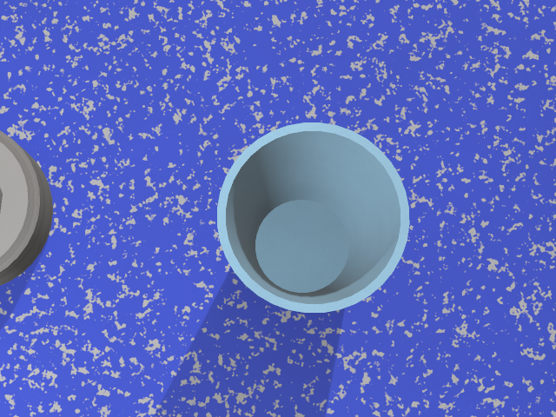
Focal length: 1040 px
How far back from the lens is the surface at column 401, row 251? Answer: 35.5 cm.
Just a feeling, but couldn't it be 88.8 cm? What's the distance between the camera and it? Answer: 35.5 cm.
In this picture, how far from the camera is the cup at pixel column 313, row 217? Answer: 44.7 cm.
